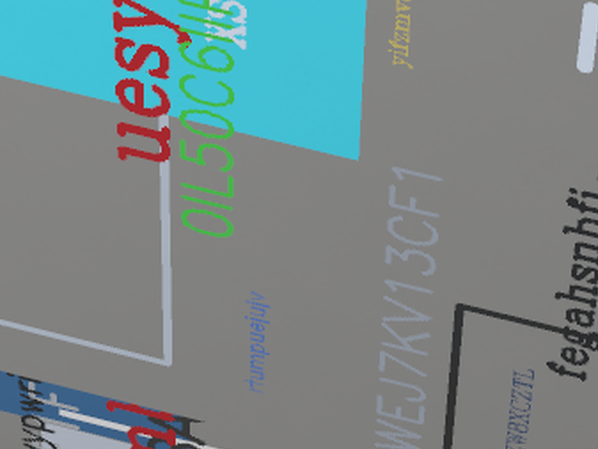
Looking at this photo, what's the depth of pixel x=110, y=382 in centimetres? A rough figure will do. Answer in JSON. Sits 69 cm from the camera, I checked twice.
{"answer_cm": 69}
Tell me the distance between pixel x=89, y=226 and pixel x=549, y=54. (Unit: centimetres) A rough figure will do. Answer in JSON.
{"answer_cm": 11}
